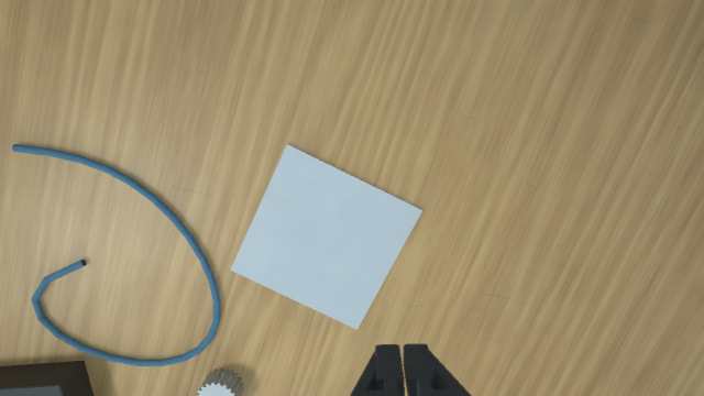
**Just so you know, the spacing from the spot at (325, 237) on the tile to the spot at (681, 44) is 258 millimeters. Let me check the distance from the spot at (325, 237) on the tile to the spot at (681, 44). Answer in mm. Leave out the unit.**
258

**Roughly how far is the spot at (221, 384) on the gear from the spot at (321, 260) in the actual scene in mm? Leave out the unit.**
121

